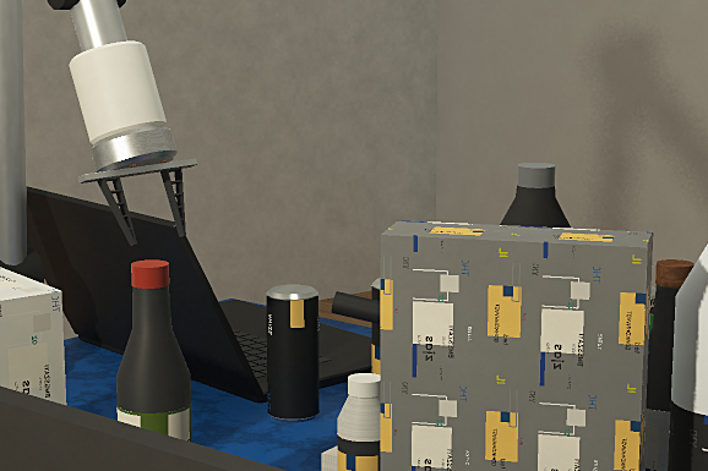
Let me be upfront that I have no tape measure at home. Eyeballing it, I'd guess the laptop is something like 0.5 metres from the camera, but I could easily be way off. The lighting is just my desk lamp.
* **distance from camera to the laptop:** 1.7 metres
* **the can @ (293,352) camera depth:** 1.6 metres
